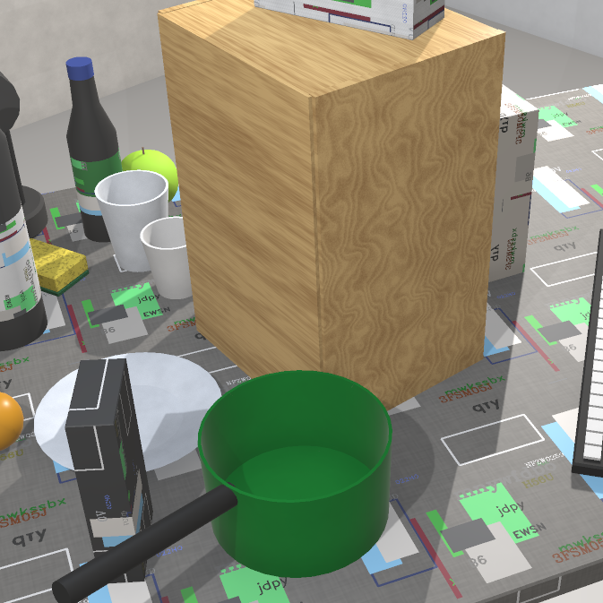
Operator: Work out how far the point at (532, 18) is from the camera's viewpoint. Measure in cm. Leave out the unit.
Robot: 424.6
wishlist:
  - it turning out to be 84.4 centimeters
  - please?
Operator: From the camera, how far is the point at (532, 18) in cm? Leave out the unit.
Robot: 424.6
